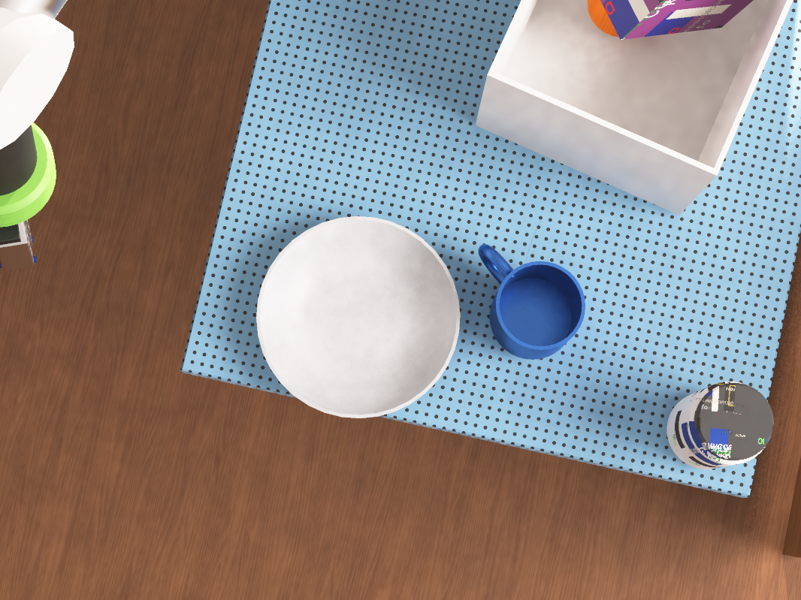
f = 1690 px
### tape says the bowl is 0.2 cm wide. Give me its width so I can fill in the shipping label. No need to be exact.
About 0.2 m, going by the photo. Is 0.2 cm a typo?

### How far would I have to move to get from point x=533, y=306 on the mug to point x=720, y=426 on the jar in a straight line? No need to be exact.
0.2 m.

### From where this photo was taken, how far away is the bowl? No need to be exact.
1.5 m.

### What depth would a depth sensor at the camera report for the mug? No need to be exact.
1.5 m.

